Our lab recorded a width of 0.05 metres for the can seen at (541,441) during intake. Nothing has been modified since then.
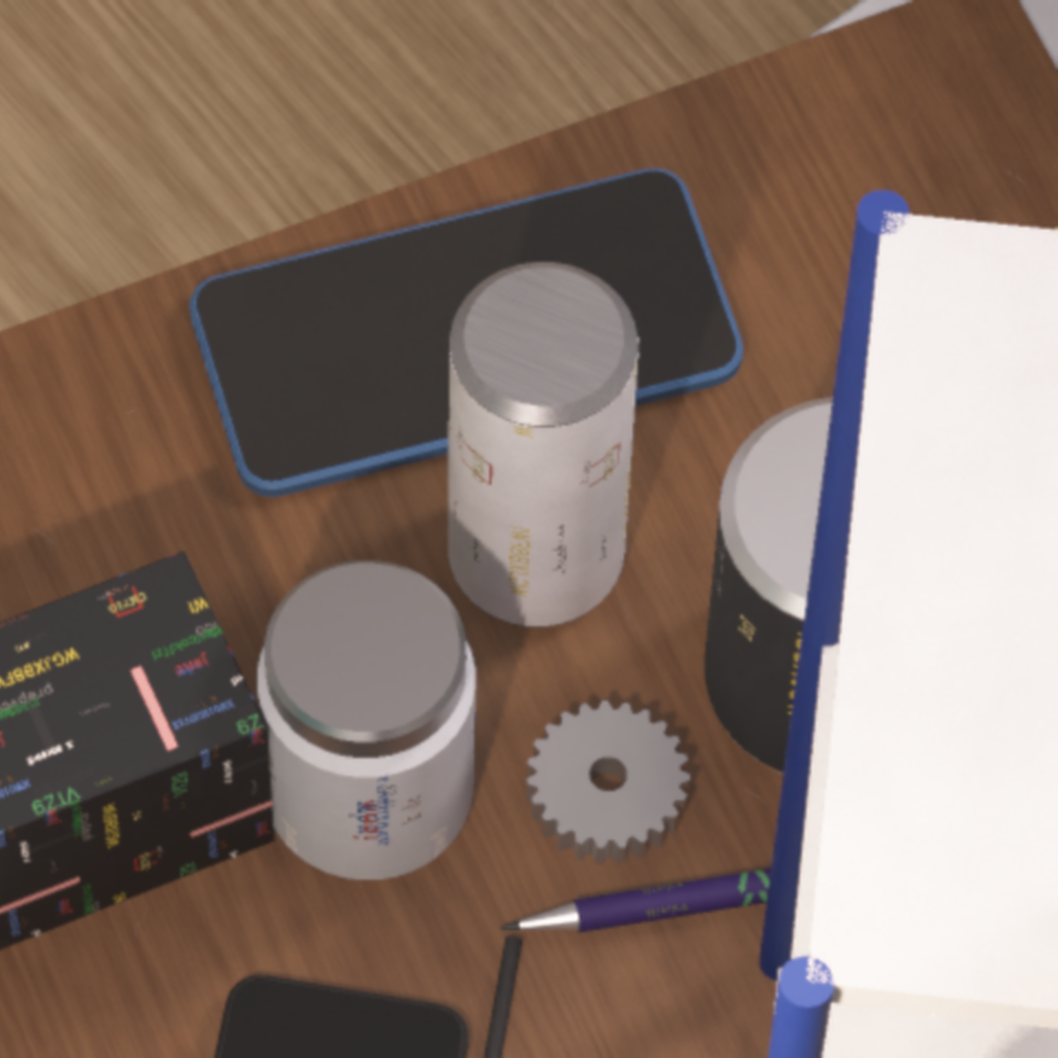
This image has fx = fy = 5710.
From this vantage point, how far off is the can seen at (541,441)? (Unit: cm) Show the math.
Physical size = 5.0 cm (given)
Endpoints: (451, 443), (632, 446)
Size in pixels = √((632 − 451)² + (446 − 443)²) = 181 px
Depth = focal length × physical size ÷ size in pixels = 5710 × 5.0 ÷ 181 = 157.7 cm
